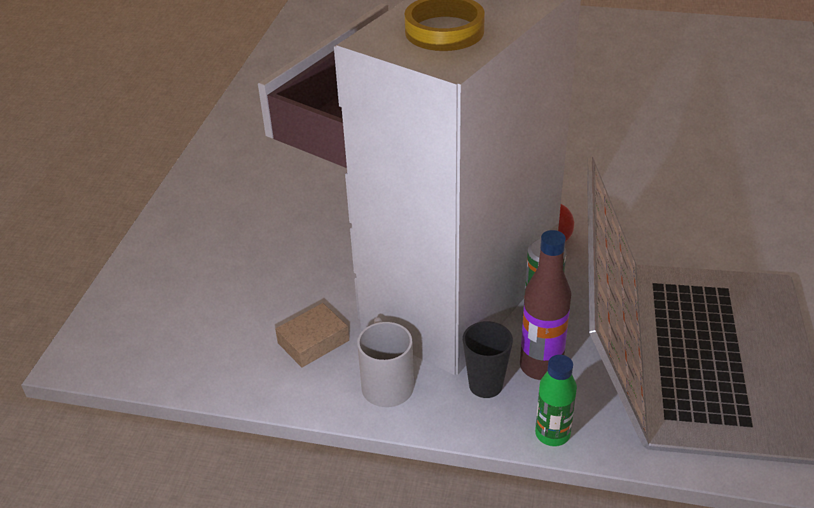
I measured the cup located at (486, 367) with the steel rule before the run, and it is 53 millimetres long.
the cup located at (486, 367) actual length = 53 millimetres.
